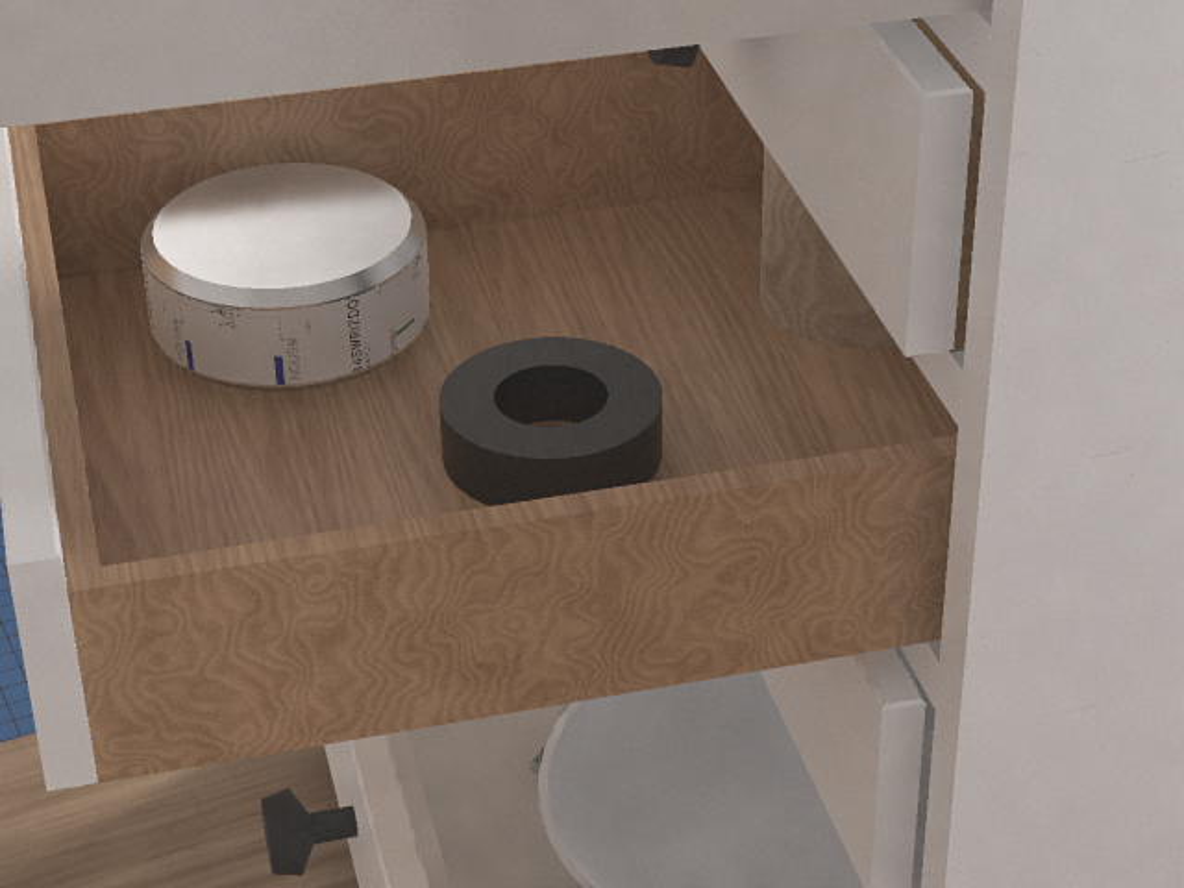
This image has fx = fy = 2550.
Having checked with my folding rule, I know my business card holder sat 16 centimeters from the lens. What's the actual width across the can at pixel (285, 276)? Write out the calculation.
Distance ≈ 75.1 cm
Edges: (147, 287), (426, 266)
Apparent span = √((426 − 147)² + (287 − 266)²) = 280 px
Actual span = distance × apparent span ÷ focal length = 75.1 × 280 ÷ 2550 = 8.2 cm
